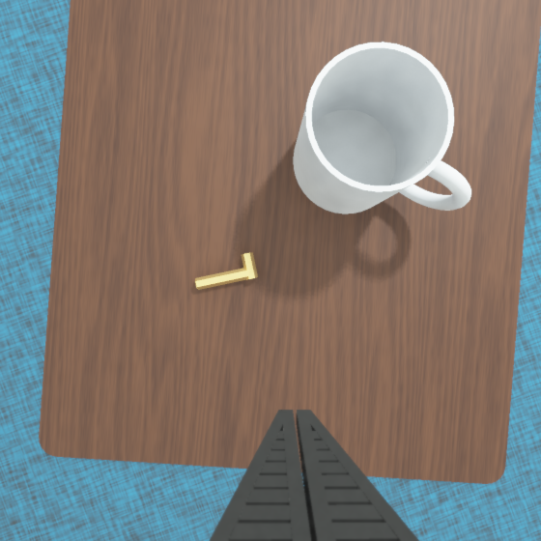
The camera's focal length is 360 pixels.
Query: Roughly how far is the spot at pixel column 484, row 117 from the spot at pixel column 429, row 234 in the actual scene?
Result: 9.9 centimeters
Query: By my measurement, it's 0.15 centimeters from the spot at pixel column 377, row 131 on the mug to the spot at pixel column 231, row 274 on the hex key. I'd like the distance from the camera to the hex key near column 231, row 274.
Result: 26.9 centimeters
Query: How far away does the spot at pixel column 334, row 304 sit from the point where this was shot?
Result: 27.9 centimeters
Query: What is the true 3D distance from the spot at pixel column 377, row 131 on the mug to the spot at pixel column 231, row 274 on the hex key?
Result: It looks closer to 15.3 centimeters, so I'd double-check that 0.15 centimeters.
